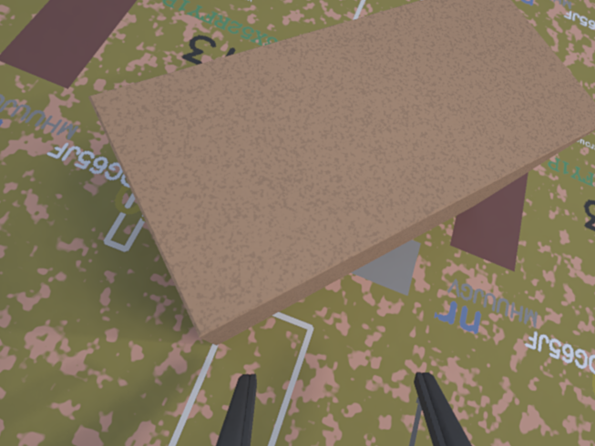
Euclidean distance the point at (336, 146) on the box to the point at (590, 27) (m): 0.348
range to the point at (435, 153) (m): 0.13
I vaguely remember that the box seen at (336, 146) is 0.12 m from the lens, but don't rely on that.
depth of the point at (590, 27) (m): 0.321
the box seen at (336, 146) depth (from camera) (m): 0.124
